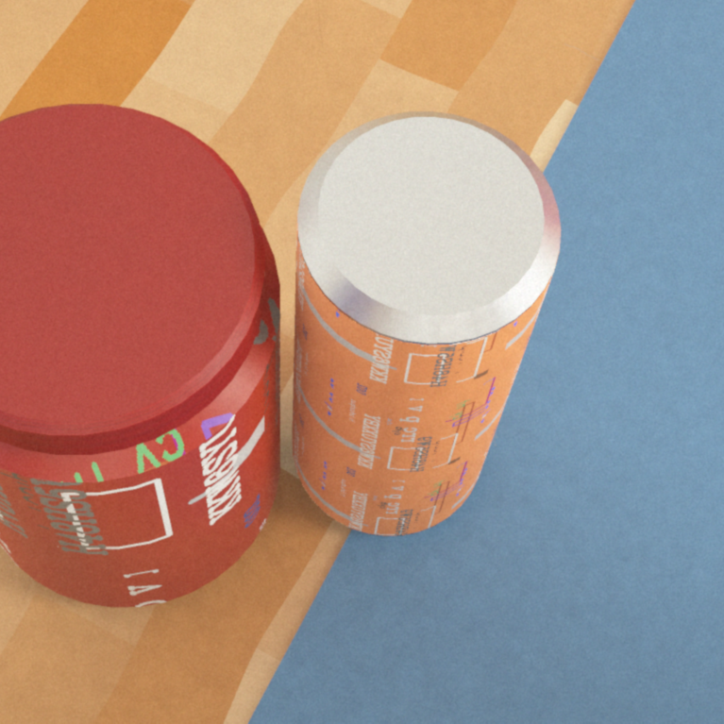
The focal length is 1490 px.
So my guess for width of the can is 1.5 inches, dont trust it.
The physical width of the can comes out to 2.1 inches.
